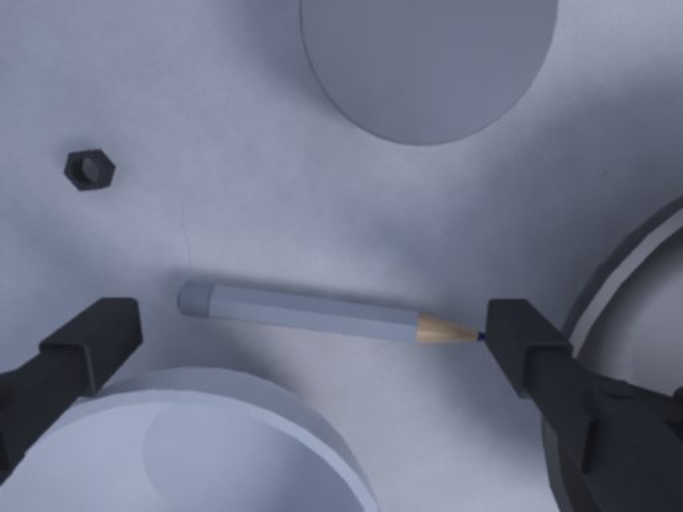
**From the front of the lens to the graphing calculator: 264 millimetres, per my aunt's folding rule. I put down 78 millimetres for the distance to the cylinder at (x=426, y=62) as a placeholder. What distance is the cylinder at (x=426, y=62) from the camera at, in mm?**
90 millimetres

